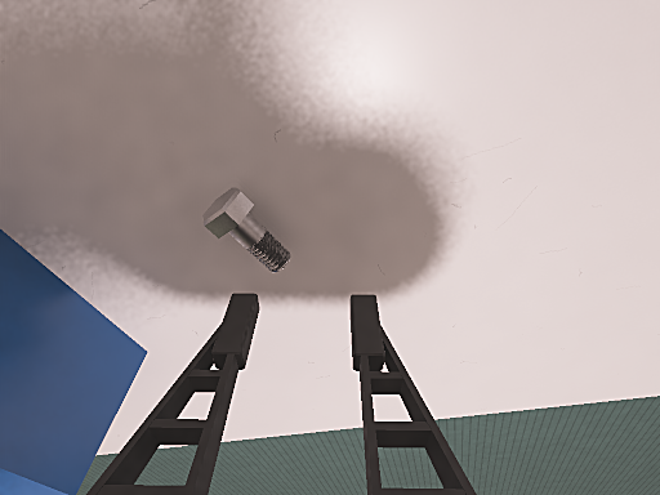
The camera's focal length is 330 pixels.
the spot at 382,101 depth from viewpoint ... 9.5 cm
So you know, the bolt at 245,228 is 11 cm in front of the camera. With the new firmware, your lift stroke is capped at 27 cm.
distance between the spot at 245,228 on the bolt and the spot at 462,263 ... 8.6 cm
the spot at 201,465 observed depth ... 7.7 cm
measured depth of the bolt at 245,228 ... 11 cm
